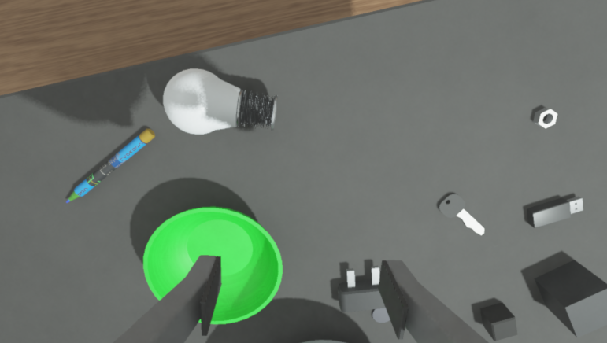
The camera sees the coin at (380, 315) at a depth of 13.4 inches.
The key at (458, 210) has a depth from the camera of 12 inches.
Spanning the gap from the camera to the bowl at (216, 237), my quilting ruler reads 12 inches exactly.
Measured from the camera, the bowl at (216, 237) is 12 inches away.
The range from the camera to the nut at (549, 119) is 11.3 inches.
